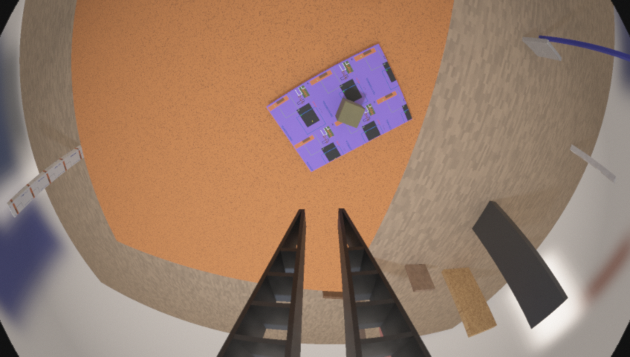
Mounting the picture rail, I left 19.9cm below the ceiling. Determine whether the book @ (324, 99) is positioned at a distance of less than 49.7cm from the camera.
Yep.
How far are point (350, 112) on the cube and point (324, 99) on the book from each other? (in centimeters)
Approximately 5.5cm.
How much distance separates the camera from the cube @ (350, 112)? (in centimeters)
Approximately 32.6cm.
